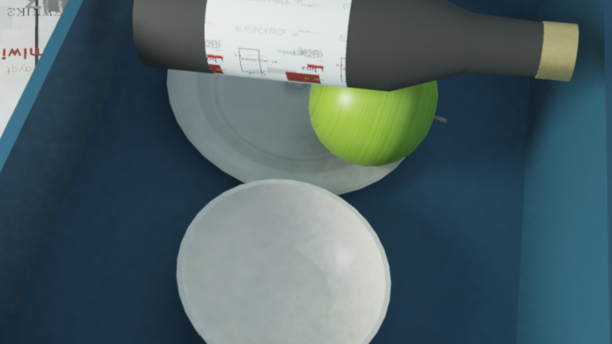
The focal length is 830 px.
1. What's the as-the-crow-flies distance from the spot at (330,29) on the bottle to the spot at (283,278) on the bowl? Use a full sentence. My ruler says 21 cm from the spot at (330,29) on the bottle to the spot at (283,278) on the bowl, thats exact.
A string stretched from the spot at (330,29) on the bottle to the spot at (283,278) on the bowl would measure 21 cm.
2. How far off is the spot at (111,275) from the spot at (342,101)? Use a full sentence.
The 3D distance between the spot at (342,101) and the spot at (111,275) comes to 22.7 cm.
